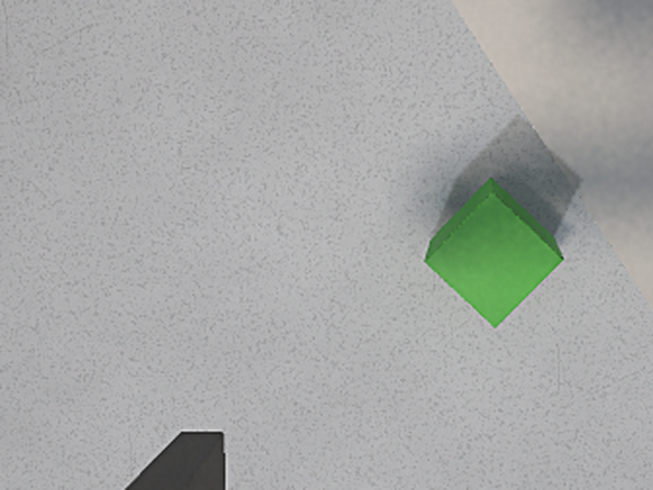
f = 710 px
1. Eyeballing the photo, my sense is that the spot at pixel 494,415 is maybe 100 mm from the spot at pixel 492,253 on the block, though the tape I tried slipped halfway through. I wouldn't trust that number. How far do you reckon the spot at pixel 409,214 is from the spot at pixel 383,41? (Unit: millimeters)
64 mm
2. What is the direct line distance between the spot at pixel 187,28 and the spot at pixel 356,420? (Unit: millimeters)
162 mm
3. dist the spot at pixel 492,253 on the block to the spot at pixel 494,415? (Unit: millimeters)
79 mm
